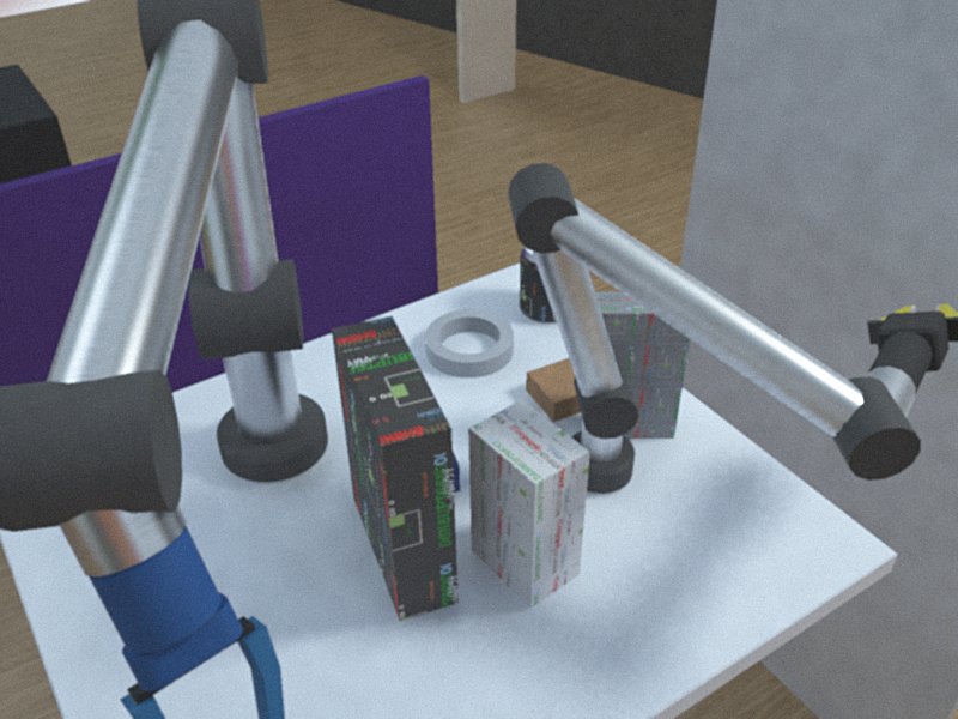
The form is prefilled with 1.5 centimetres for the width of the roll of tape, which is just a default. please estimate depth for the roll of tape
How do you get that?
Actual size ≈ 10.7 cm
Edge pixels: (425, 343), (513, 343)
Size in pixels = 513 - 425 = 88 px
Focal length ≈ 960 px
Depth = focal length · actual size / size in pixels = 960 · 10.7 / 88 = 116.7 cm
